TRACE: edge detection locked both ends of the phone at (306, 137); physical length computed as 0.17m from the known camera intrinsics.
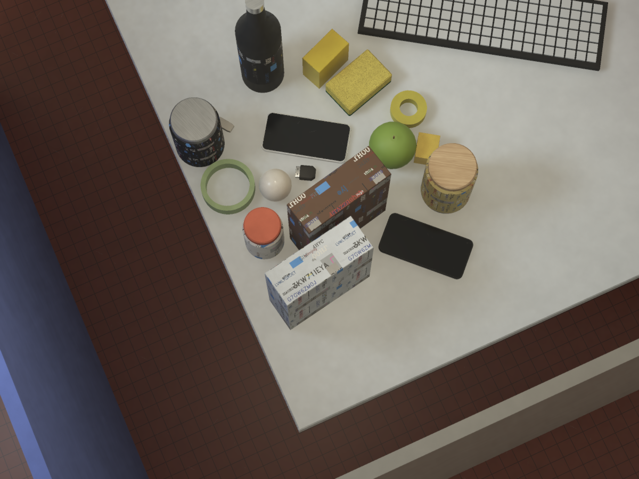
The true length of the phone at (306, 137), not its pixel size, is 0.17m.
